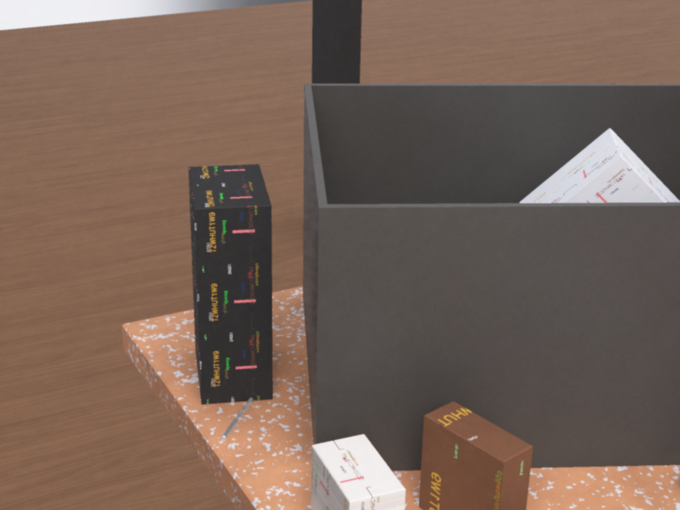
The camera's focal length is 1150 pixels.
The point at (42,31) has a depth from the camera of 503.5 cm.
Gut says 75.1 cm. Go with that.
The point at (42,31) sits 503.5 cm from the camera.
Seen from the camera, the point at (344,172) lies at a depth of 109.9 cm.
